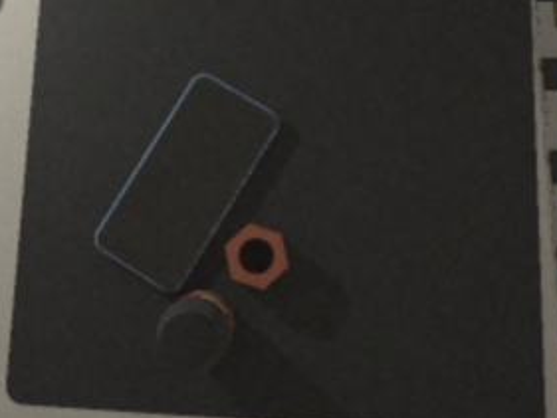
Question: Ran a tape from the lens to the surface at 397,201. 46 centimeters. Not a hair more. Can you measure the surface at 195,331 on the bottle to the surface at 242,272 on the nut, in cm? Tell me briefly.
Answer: Straight line: 9.3 centimetres.

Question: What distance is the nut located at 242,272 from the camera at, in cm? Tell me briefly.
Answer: That's 43.4 centimetres.

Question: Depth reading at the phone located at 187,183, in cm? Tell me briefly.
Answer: It's 44.8 centimetres away.

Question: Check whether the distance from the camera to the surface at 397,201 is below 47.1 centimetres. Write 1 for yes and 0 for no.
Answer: 1

